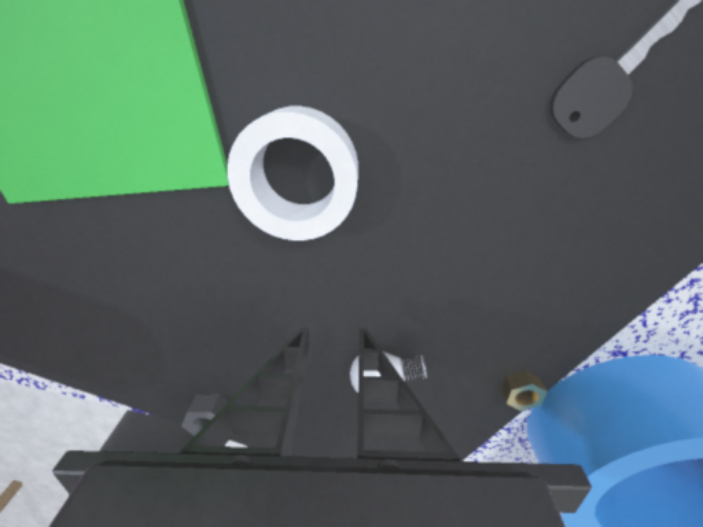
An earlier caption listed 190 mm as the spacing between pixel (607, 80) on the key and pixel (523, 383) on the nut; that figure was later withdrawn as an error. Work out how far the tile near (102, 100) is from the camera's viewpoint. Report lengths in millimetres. Around 134 mm.
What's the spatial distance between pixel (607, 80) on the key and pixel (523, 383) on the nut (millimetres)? Around 148 mm.
